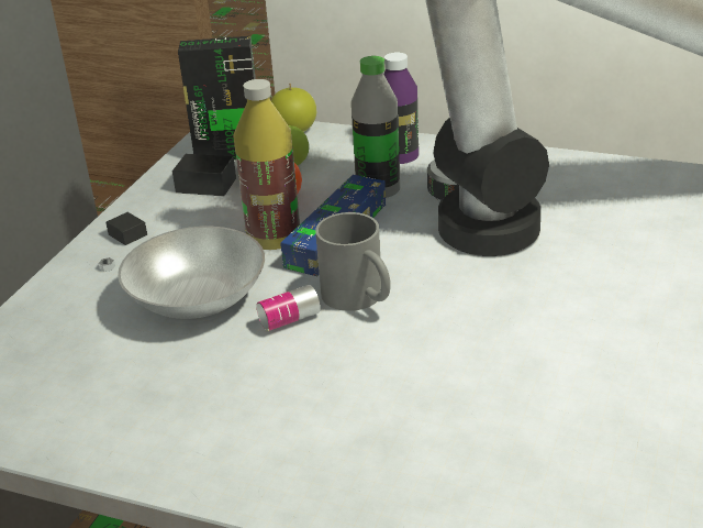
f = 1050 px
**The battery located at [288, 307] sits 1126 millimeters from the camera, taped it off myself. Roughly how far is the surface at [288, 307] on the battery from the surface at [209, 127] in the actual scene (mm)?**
I get 424 millimeters.

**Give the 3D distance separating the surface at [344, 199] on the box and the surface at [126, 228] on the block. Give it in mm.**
I get 273 millimeters.

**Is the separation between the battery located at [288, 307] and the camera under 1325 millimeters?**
yes

